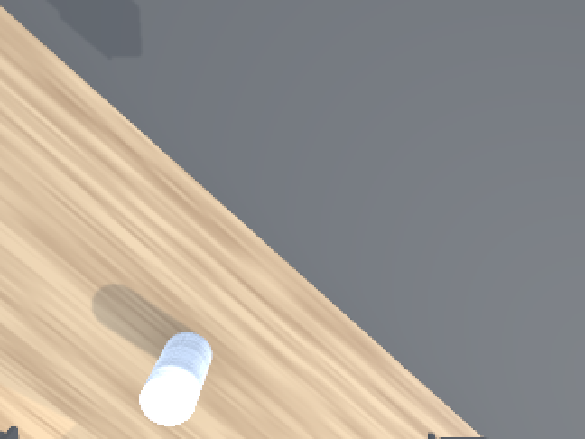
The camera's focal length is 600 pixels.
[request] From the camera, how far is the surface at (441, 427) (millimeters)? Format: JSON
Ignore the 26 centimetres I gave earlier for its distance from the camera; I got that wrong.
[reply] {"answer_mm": 292}
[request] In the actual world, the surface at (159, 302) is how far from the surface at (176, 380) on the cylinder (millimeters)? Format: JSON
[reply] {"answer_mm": 48}
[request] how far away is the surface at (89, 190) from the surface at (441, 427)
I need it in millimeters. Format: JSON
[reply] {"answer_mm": 202}
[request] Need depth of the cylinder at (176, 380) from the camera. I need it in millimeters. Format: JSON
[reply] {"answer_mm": 243}
